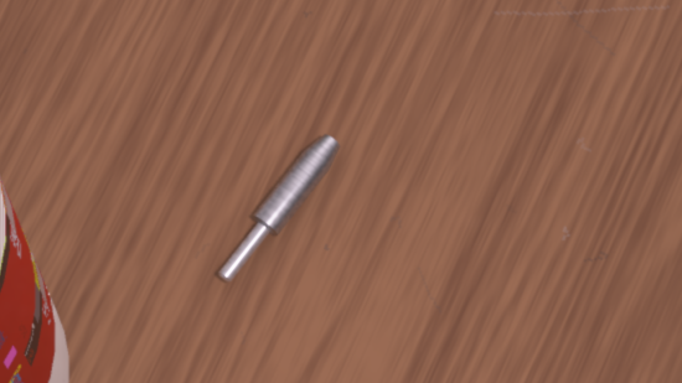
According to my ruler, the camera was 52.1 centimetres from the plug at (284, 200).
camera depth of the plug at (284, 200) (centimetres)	52.1
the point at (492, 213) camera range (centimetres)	52.9
